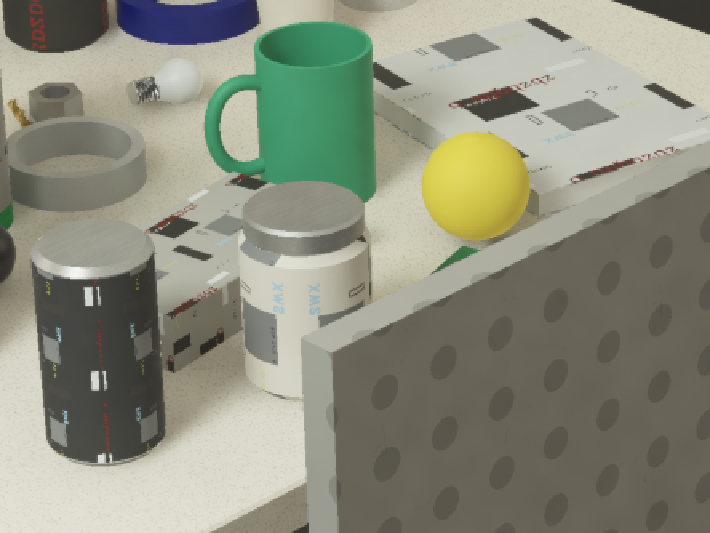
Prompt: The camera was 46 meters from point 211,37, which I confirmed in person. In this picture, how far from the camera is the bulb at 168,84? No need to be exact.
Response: 2.2 meters.

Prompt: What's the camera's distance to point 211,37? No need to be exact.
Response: 46 meters can't be right. It looks like about 2.3 meters.

